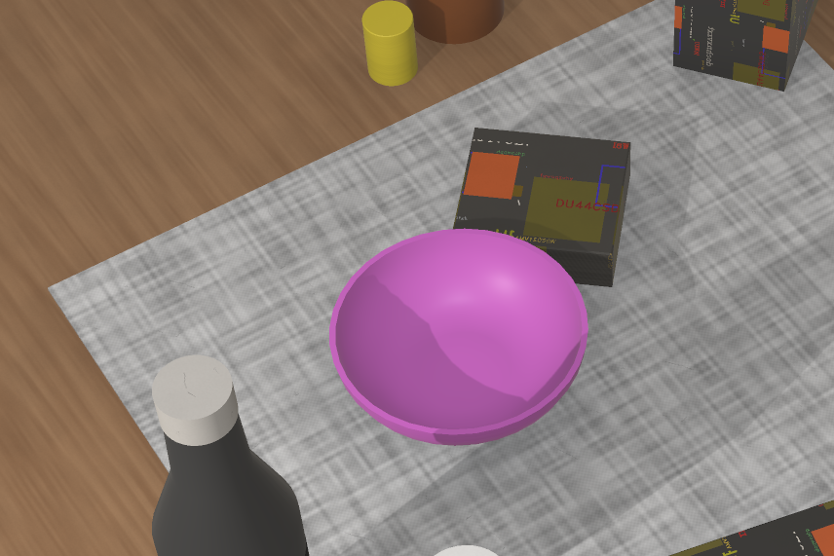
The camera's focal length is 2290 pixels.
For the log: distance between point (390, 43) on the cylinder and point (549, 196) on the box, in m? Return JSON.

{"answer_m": 0.137}

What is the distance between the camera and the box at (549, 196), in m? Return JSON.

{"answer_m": 1.179}

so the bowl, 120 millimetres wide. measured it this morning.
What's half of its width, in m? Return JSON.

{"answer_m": 0.06}

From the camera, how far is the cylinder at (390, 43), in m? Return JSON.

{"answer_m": 1.185}

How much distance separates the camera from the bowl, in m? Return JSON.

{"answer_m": 1.107}

